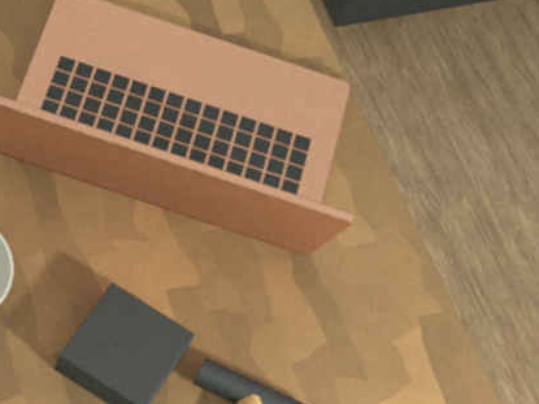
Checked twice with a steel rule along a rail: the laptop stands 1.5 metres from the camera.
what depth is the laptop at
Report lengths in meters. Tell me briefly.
1.5 metres from the camera.
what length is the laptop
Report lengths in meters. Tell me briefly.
It's 0.32 metres long.
